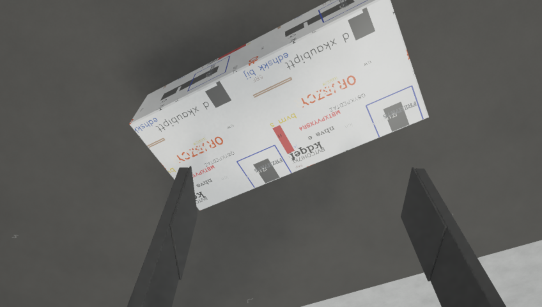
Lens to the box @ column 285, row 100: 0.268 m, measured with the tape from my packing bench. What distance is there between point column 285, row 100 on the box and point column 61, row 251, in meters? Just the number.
0.321

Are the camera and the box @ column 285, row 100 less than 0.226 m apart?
No

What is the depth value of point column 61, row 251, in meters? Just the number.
0.426

